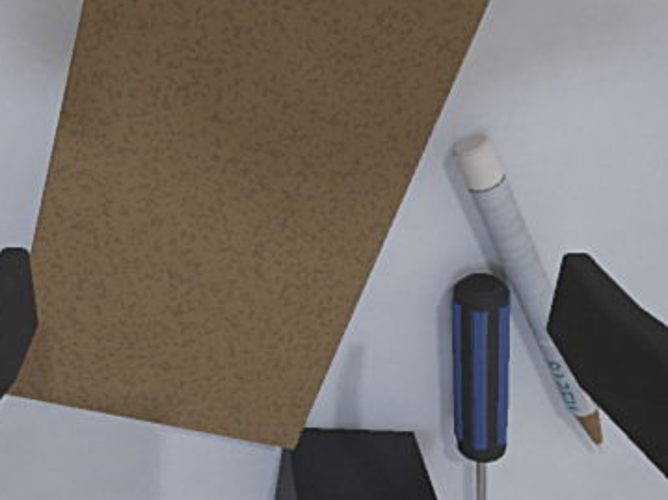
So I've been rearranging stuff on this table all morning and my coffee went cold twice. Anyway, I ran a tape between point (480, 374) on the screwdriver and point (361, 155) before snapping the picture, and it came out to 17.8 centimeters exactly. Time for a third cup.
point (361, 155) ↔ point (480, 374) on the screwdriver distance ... 17.8 centimeters
